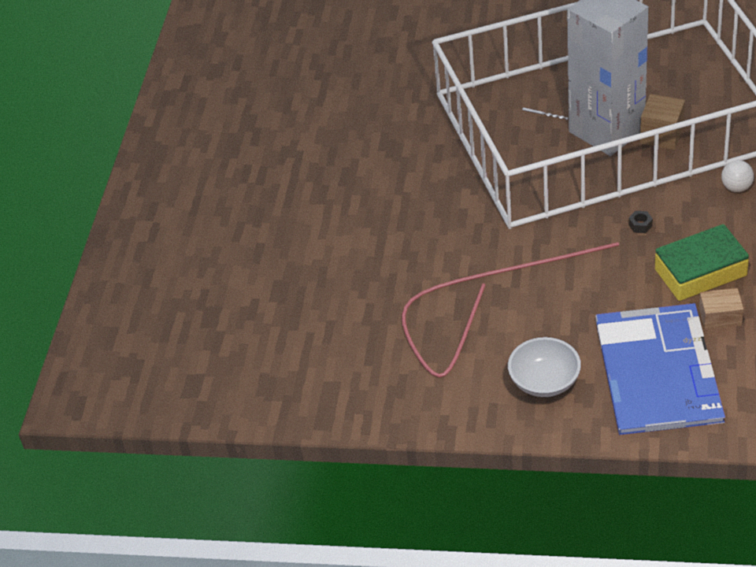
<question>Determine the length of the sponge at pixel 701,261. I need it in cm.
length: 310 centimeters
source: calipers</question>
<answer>310 centimeters can't be right. It looks like about 10 centimeters.</answer>
